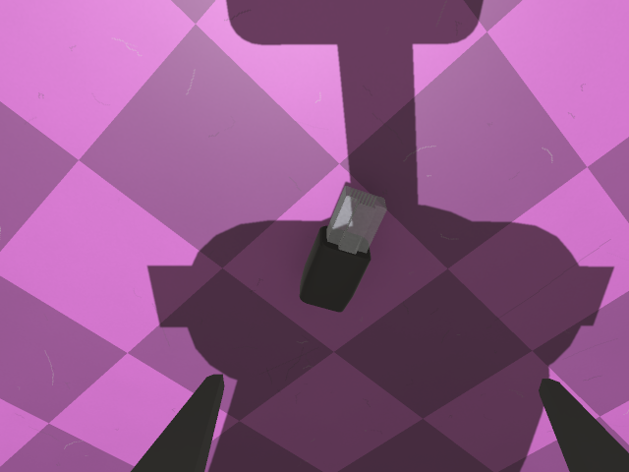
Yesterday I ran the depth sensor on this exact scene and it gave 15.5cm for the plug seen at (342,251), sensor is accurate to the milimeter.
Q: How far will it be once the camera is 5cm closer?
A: Going by the figure you gave, it's 10.5cm.
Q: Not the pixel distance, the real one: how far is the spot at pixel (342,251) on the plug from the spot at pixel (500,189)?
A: I get 5.4cm.
